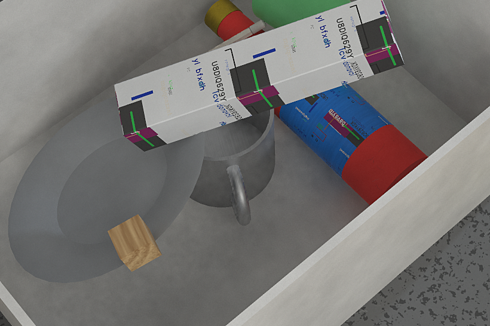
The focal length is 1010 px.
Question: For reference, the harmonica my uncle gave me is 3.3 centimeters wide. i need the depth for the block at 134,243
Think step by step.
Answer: True span ≈ 2.5 cm
Opposite edges: (117, 252), (151, 233)
Apparent span = √((151 − 117)² + (252 − 233)²) = 39 px
Depth = focal length × true span / apparent span = 1010 × 2.5 / 39 = 64.7 cm
